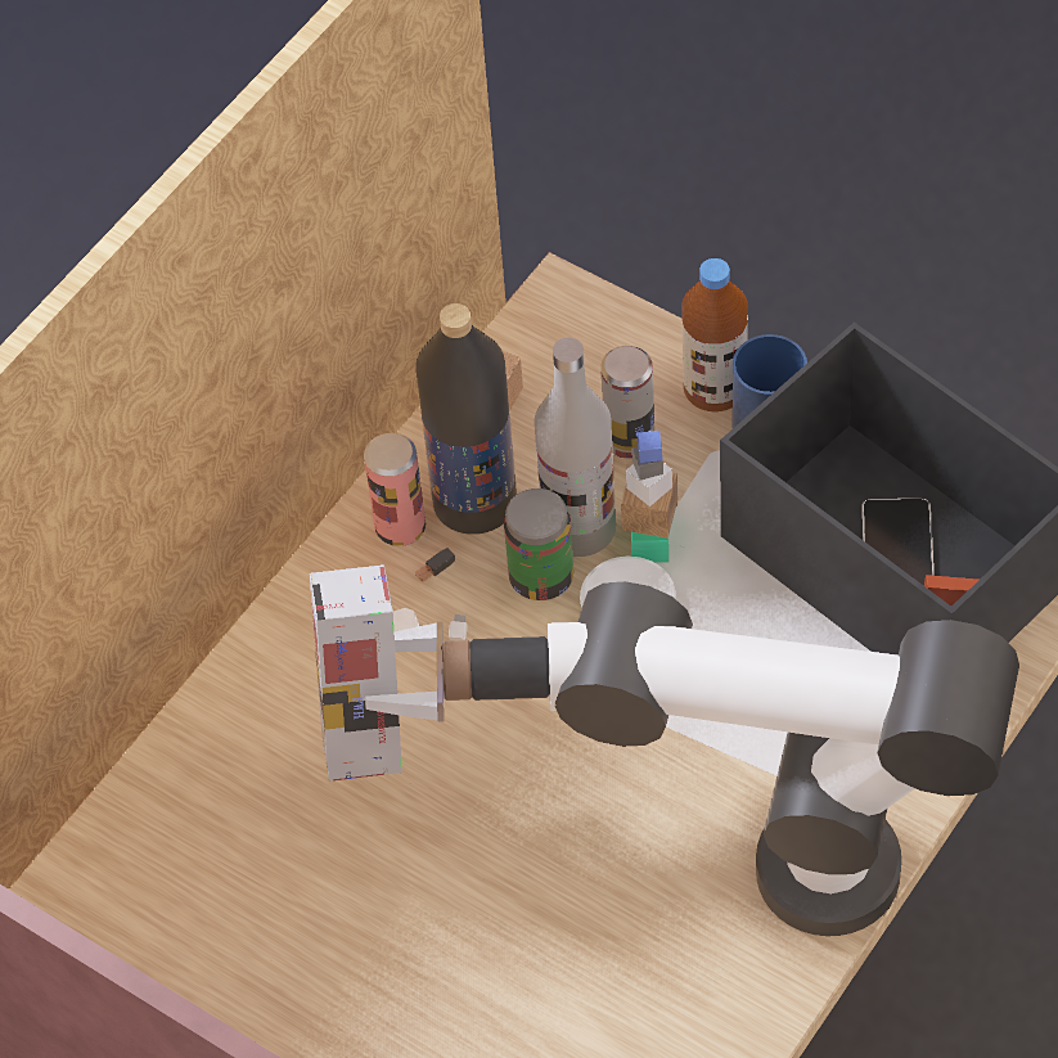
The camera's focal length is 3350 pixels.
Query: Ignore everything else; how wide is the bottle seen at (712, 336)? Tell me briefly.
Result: Roughly 7 centimeters.
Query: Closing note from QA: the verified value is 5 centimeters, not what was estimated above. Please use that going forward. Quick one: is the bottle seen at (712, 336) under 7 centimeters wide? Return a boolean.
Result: true
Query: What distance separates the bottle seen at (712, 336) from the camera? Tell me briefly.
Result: Depth: 259 centimeters.
